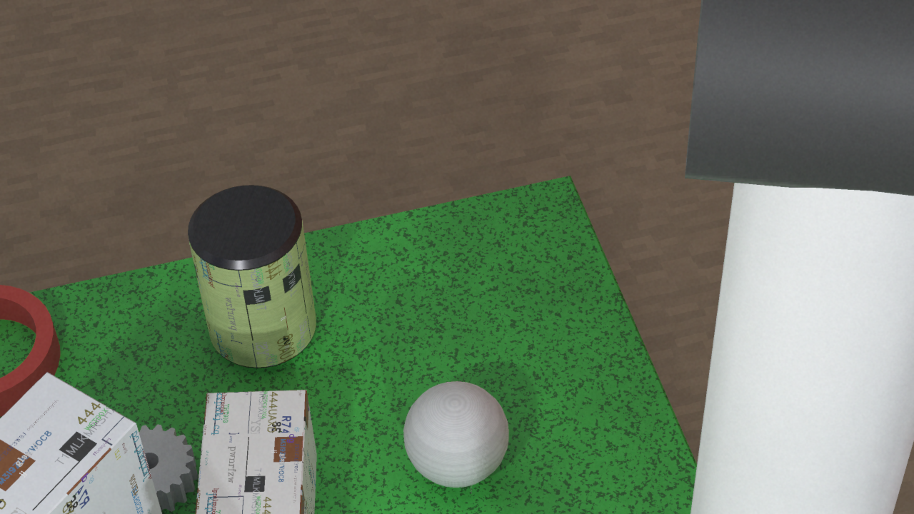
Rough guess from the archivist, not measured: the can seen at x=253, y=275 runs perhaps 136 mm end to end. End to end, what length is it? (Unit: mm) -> I make the can seen at x=253, y=275 about 125 mm.
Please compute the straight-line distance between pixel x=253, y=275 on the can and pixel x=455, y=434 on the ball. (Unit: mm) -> That's roughly 166 mm.
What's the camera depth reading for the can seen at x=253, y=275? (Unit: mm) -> Maybe 1096 mm.
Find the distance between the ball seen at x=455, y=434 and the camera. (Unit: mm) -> Approximately 1058 mm.
